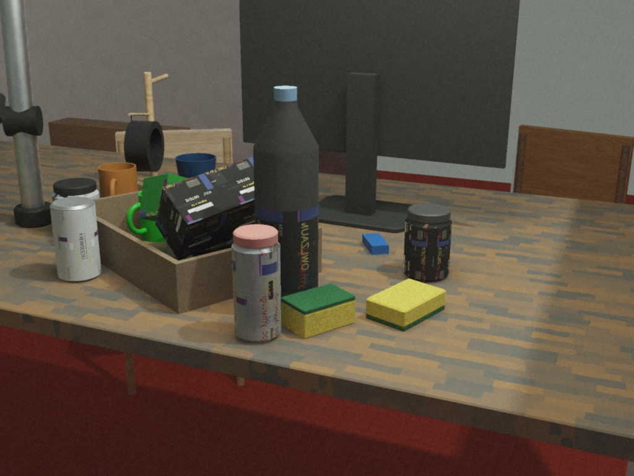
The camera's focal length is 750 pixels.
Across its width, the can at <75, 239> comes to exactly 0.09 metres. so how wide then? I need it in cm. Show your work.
Real span: about 9.0 cm (given)
There's nothing to calculate: the width is 9.0 cm.
